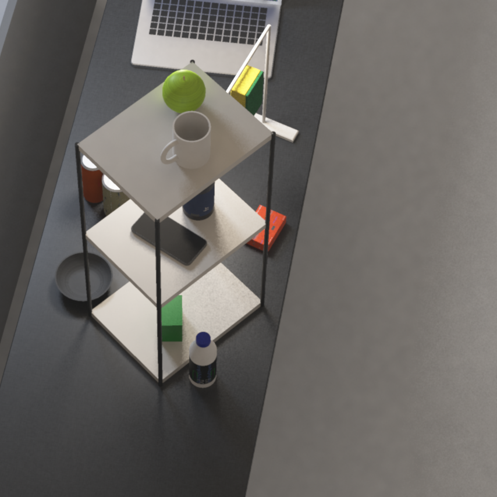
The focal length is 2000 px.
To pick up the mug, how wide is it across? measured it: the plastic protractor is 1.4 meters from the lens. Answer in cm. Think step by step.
Distance ≈ 360.8 cm
Endpoints: (172, 136), (210, 143)
Span in the image = √((210 − 172)² + (143 − 136)²) = 39 px
Actual span = distance × span in the image / focal length = 360.8 × 39 / 2000 = 7.0 cm
